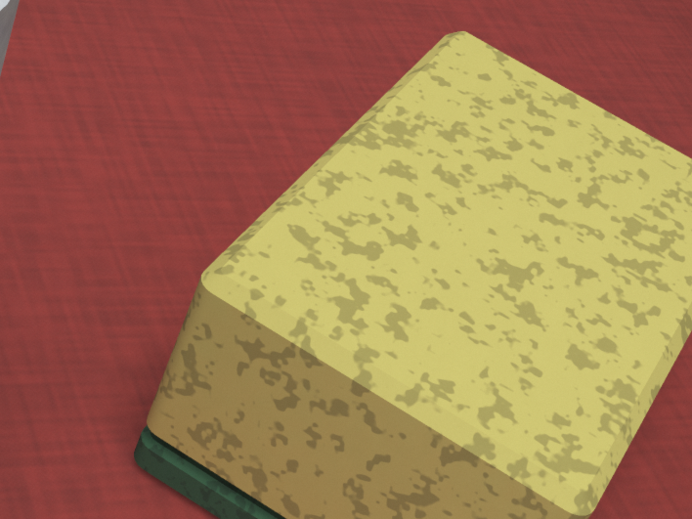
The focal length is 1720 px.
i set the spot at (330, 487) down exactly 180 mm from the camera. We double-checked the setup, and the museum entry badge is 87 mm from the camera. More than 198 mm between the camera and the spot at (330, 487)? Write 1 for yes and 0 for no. 0
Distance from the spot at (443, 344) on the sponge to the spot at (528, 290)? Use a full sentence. The Euclidean distance from the spot at (443, 344) on the sponge to the spot at (528, 290) measures 16 mm.
